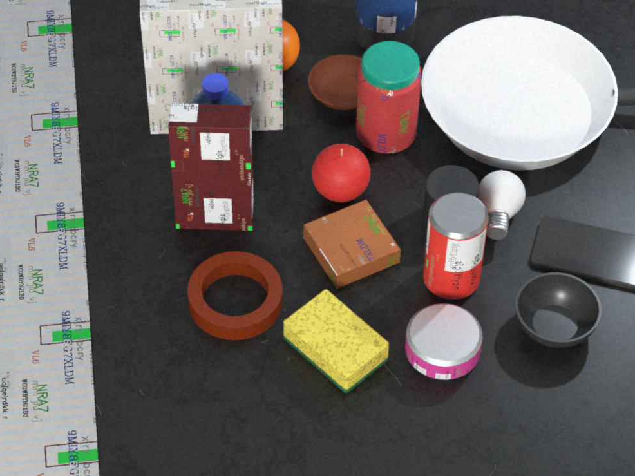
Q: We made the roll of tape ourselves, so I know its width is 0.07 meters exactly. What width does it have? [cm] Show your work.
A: True span = 7.0 cm, as given
There's nothing to calculate: the width is 7.0 cm.
